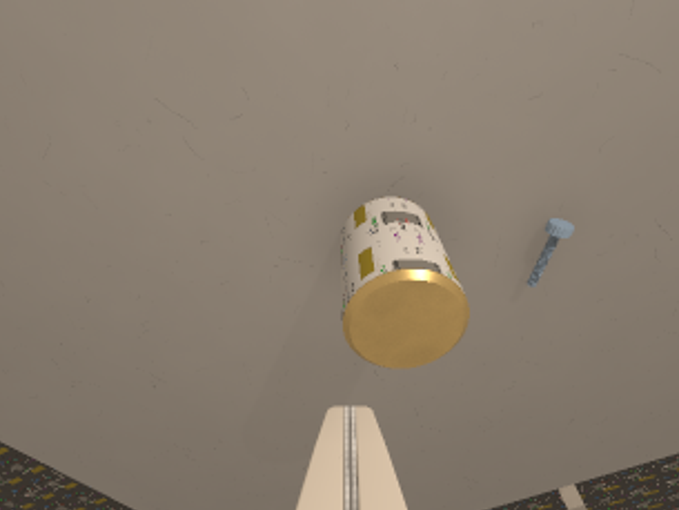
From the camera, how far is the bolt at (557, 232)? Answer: Approx. 30.3 centimetres
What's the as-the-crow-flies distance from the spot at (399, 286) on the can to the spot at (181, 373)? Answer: Approx. 28 centimetres
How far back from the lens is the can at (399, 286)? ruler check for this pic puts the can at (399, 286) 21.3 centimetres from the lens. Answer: 21.3 centimetres
